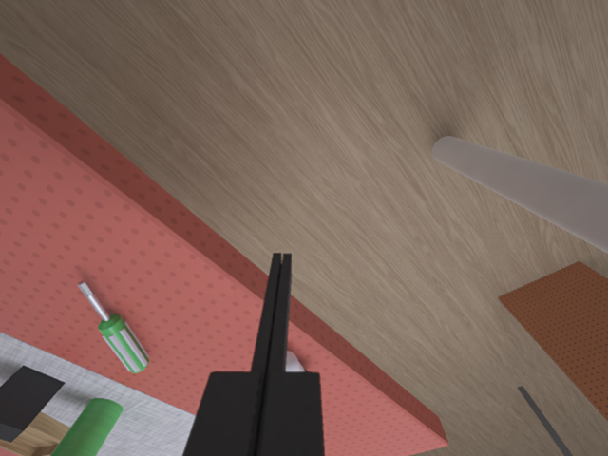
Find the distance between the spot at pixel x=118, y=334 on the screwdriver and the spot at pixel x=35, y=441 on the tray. 29.9 centimetres
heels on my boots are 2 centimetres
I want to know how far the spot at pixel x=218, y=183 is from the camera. 94.9 centimetres
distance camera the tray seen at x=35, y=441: 29.1 centimetres
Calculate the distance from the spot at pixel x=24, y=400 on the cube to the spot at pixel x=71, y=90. 102.3 centimetres
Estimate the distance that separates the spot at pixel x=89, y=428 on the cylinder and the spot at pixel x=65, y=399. 5.4 centimetres
